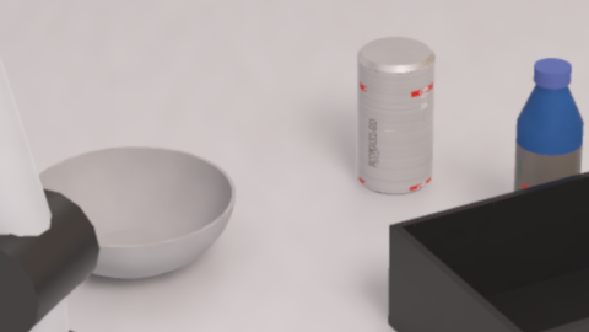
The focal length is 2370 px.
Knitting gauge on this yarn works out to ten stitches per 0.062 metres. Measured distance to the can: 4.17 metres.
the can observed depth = 4.17 metres
